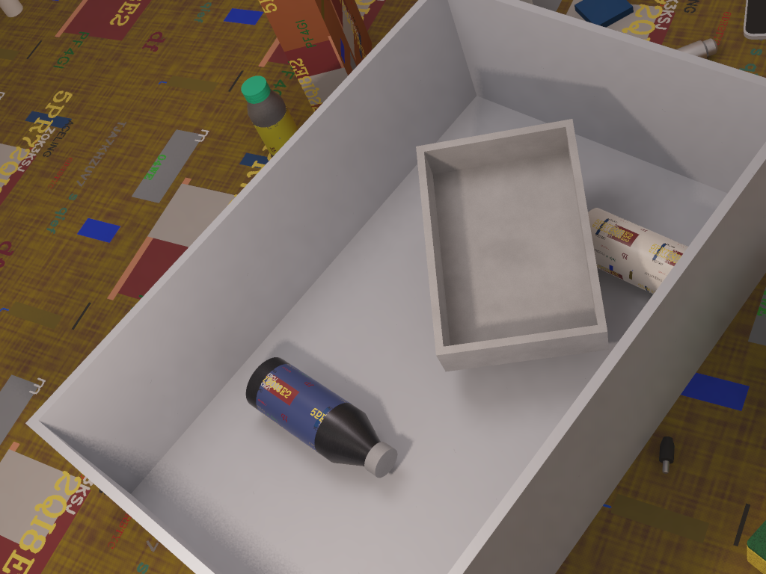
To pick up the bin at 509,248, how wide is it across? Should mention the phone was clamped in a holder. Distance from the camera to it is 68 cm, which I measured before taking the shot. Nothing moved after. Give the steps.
Distance from the camera = 68.0 cm (given)
Edges: (427, 261), (591, 234)
Size in pixels = √((591 - 427)² + (261 - 234)²) = 166 px
Focal length ≈ 1020 px
True size = distance from the camera × size in pixels / focal length = 68.0 × 166 / 1020 = 11.1 cm
